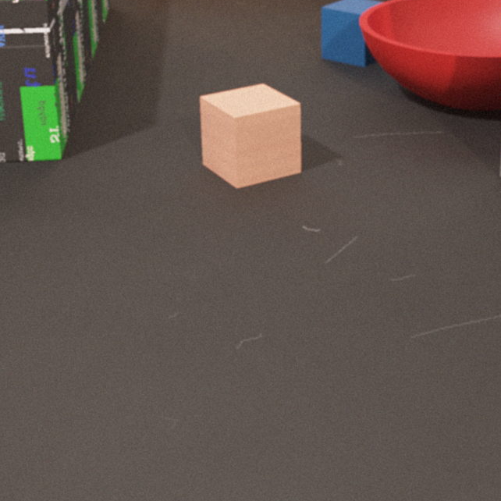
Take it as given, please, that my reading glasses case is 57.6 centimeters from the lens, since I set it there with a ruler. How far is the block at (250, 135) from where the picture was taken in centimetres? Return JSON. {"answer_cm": 36.4}
